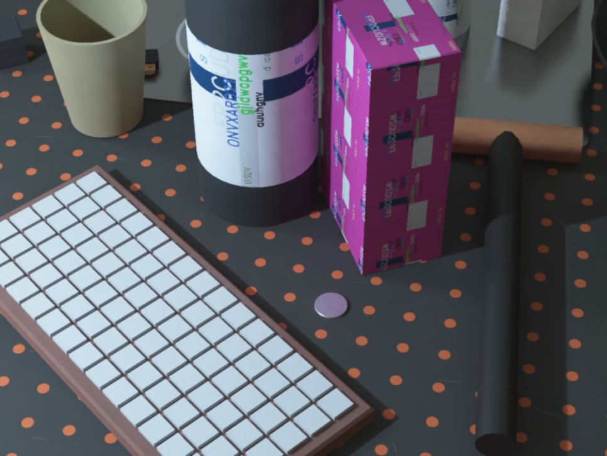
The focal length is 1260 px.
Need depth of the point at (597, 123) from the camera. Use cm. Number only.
99
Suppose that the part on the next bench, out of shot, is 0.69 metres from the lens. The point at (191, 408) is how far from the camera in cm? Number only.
77.5
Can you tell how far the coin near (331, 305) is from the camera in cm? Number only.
85.4
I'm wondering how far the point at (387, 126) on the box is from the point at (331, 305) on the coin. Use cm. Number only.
13.9
